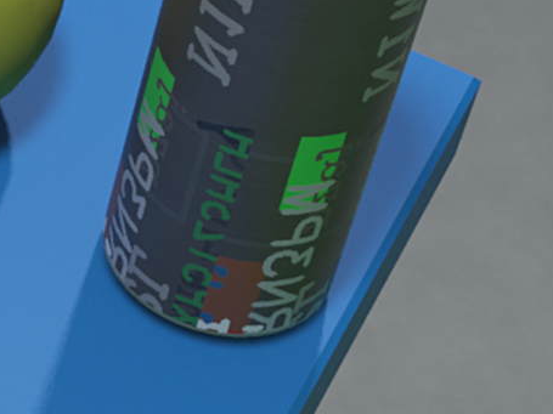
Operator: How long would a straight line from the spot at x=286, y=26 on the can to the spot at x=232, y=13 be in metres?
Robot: 0.012 metres
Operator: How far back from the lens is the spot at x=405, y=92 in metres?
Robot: 0.822 metres
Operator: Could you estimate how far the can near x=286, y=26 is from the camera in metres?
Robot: 0.682 metres
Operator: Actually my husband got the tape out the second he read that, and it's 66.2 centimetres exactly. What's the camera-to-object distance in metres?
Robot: 0.662 metres
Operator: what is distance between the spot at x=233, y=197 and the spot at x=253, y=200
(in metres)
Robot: 0.004 metres
